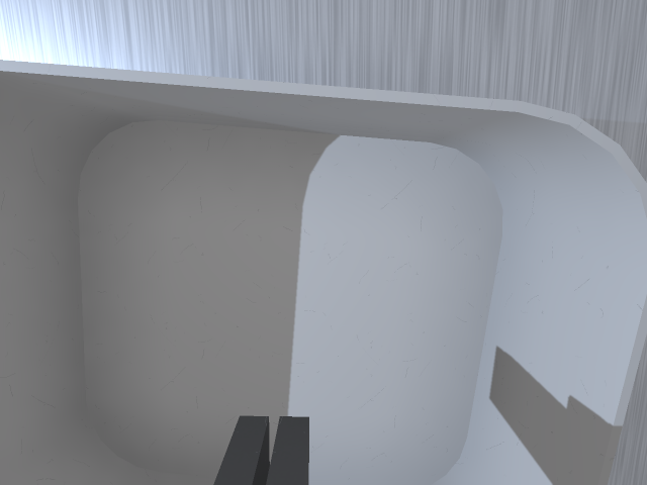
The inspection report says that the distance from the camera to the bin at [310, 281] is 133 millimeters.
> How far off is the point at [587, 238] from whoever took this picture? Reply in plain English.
84 millimeters from the camera.
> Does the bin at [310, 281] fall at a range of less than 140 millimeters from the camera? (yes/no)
yes
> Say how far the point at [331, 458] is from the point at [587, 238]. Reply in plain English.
I get 121 millimeters.
